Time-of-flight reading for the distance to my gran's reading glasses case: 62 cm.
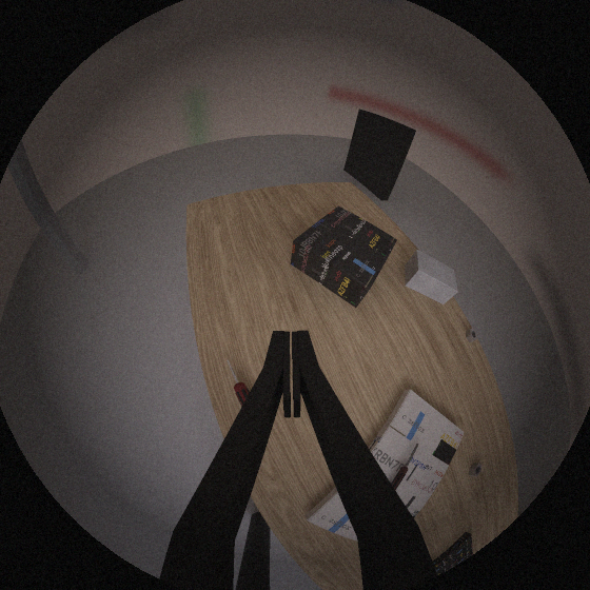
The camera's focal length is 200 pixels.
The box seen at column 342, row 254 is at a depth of 28 cm.
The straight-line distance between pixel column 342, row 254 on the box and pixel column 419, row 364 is 22 cm.
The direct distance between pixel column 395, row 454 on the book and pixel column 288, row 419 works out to 15 cm.
